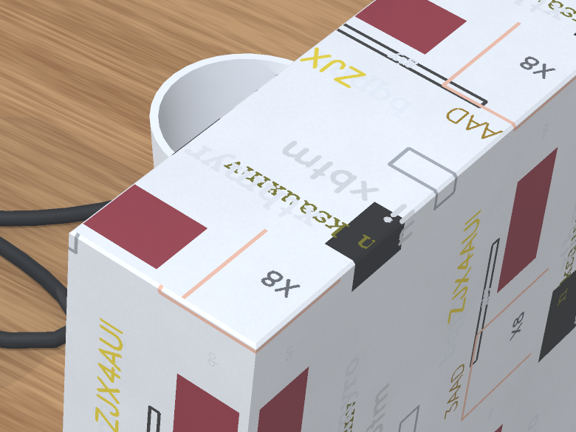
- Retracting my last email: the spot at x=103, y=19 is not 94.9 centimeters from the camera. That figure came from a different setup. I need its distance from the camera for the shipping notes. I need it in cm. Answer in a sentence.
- Measured from the camera, the spot at x=103, y=19 is 110.4 centimeters away.
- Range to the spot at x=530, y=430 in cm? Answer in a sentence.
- Along the camera's viewing axis, the spot at x=530, y=430 is 77.1 centimeters out.
